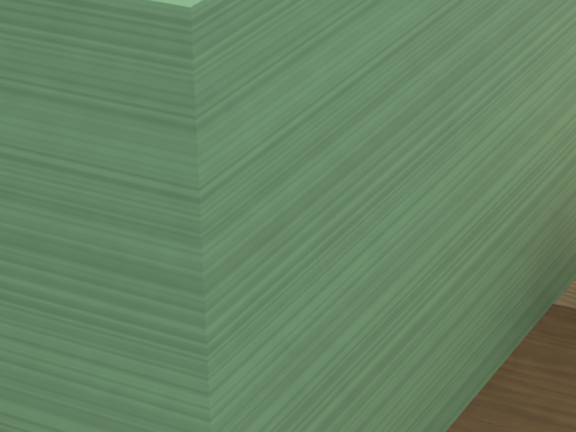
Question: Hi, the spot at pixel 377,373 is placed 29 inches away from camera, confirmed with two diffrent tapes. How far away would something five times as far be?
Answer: 145 inches

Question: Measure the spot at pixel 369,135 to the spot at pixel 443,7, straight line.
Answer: 2.8 inches

